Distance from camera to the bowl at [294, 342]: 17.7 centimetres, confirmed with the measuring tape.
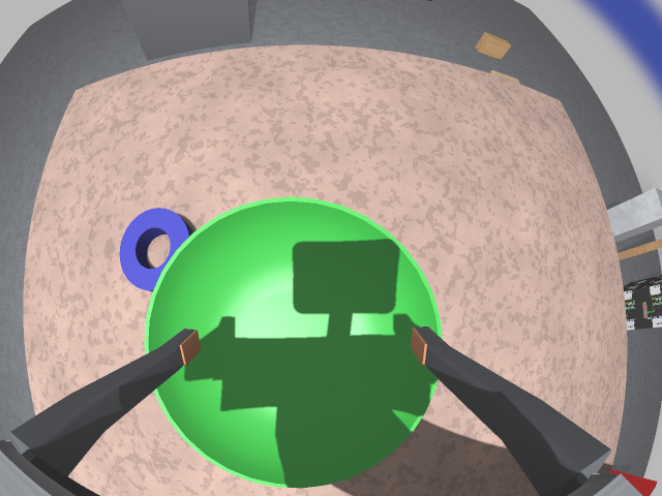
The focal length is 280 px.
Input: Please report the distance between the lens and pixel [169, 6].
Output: 88.4 centimetres.
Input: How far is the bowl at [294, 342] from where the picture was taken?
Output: That's 17.7 centimetres.
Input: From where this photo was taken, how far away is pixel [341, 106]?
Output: Depth: 23.4 centimetres.
